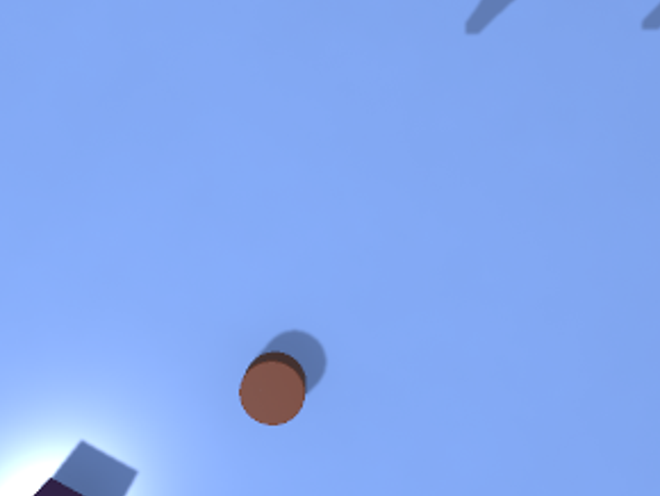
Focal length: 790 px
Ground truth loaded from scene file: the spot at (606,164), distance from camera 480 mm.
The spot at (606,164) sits 480 mm from the camera.
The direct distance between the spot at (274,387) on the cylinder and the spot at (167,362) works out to 74 mm.
